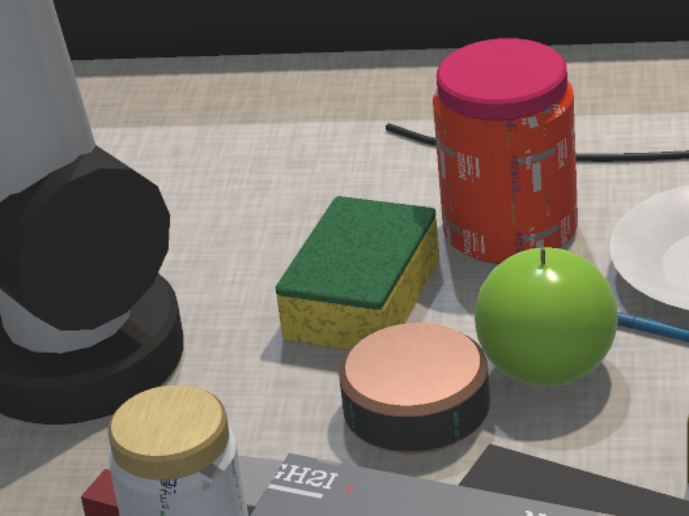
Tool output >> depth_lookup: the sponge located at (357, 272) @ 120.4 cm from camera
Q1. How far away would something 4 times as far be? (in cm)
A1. 481.6

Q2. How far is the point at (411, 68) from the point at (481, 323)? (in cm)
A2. 39.5

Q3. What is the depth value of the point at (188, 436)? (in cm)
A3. 94.1

